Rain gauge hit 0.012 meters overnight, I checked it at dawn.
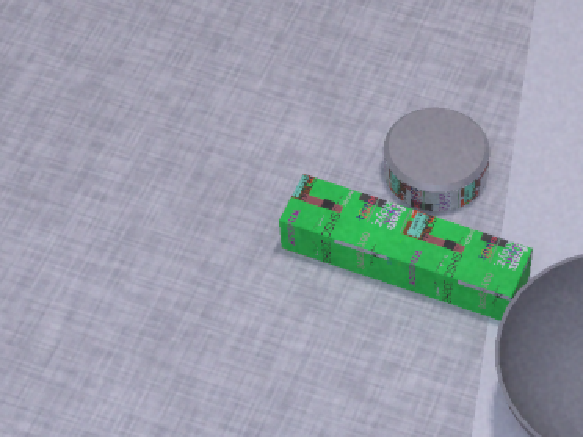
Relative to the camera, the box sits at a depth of 1.33 meters.
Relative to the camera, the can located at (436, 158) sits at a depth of 1.38 meters.
